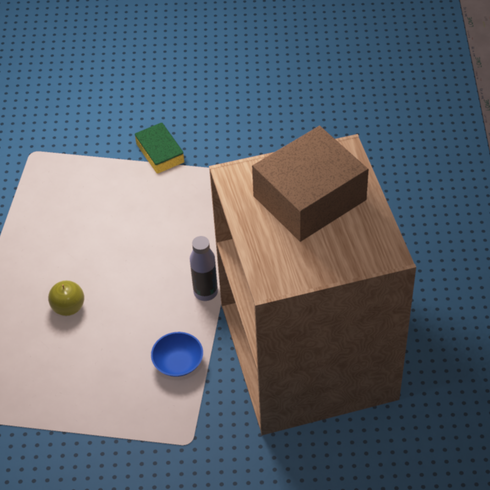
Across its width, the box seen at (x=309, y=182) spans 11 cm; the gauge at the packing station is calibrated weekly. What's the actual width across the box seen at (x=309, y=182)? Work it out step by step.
Physical size ≈ 11.0 cm (as stated)
There's nothing to calculate: the width is 11.0 cm.
